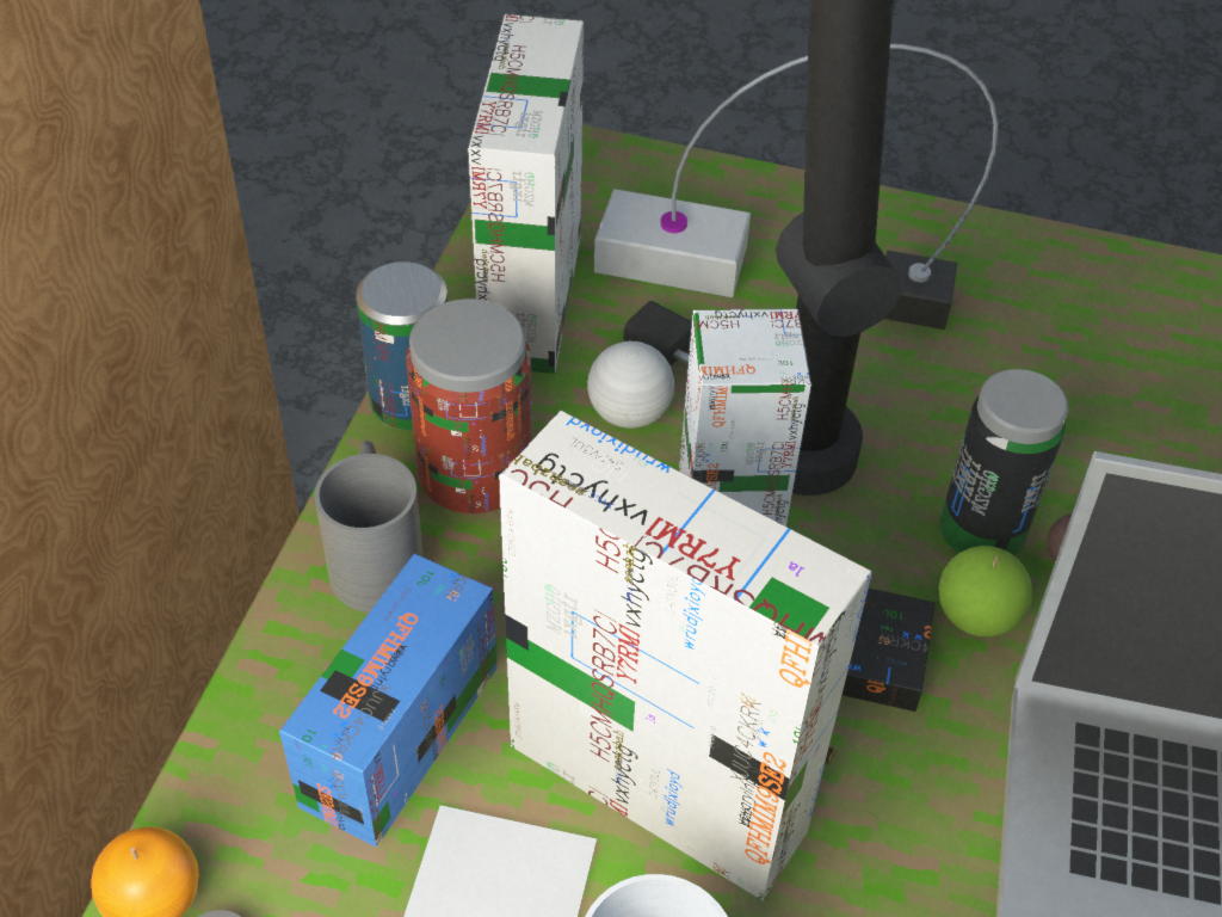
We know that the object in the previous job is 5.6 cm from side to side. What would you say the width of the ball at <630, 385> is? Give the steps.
Depth ≈ 121.1 cm
Endpoints: (600, 354), (661, 415)
Size in the image = √((661 − 600)² + (415 − 354)²) = 86 px
Focal length ≈ 1600 px
Actual size = depth × size in the image / focal length = 121.1 × 86 / 1600 = 6.5 cm
